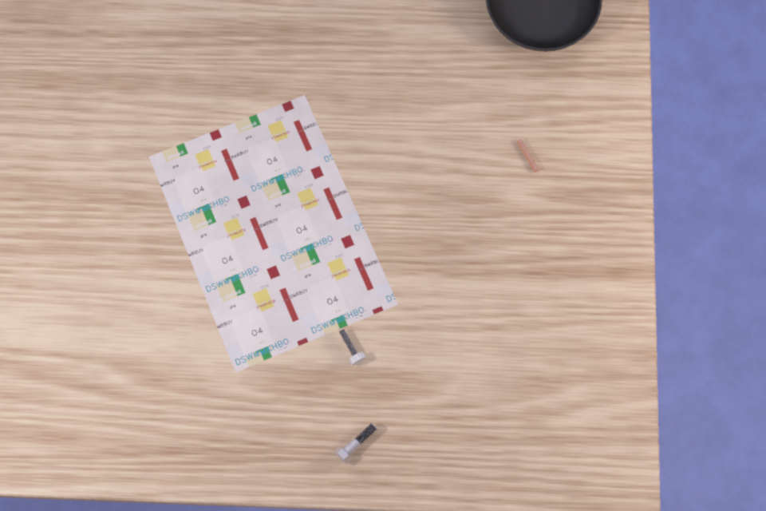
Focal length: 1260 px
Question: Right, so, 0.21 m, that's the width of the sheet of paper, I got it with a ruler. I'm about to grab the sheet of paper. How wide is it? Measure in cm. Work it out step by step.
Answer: Real span ~ 21.0 cm (from the question)
There's nothing to calculate: the width is 21.0 cm.
